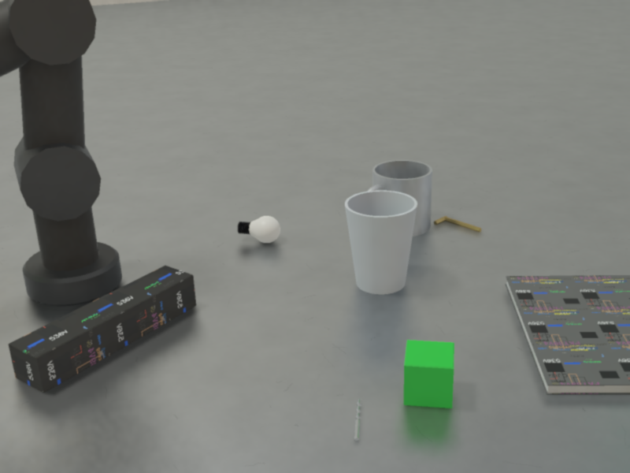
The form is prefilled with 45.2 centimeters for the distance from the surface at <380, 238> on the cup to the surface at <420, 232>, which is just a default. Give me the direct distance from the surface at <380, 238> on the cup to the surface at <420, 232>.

19.8 centimeters

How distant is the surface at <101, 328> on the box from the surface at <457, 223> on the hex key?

51.1 centimeters

